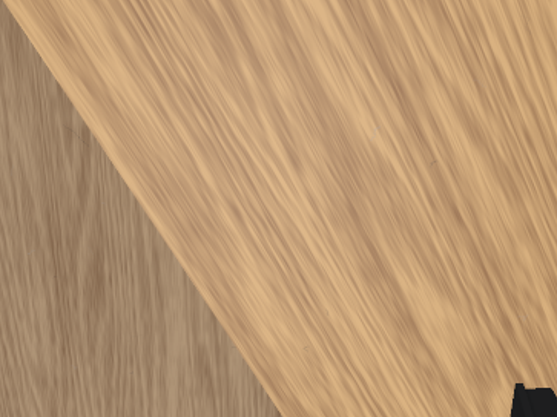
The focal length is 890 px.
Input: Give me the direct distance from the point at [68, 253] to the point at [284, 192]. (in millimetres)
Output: 88 mm or so.
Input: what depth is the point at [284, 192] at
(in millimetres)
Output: Looks like 337 mm.
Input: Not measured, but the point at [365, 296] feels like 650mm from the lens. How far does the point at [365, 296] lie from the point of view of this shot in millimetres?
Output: It's 364 mm away.
